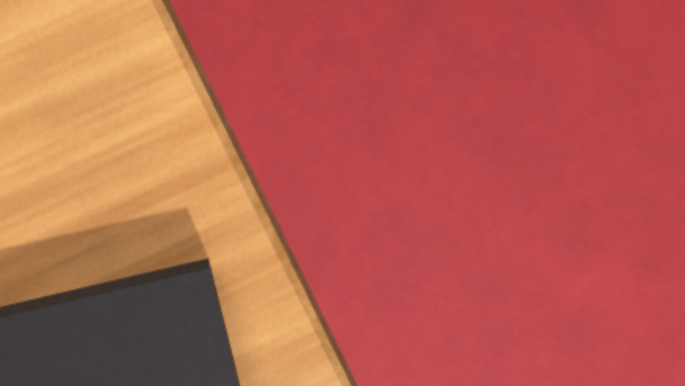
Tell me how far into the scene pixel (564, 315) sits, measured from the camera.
1.197 m
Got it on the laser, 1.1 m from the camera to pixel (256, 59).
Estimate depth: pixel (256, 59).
1.1 m
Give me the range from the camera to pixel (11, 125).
0.243 m
